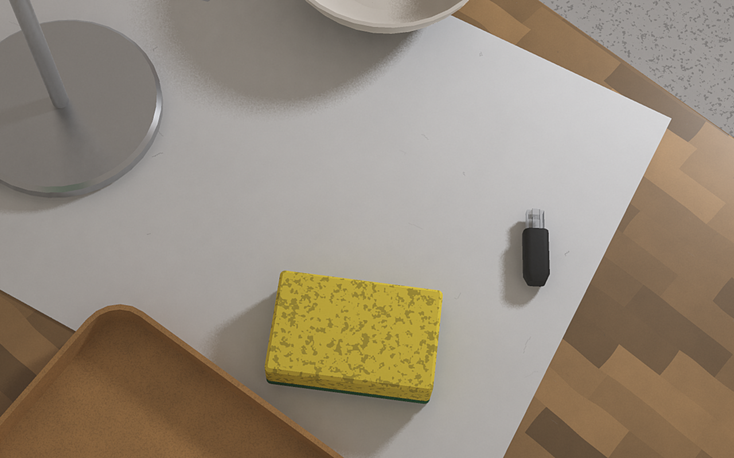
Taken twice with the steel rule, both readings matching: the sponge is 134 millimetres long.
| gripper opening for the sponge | 92 millimetres |
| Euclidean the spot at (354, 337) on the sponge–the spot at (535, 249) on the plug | 178 millimetres |
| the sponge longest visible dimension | 134 millimetres |
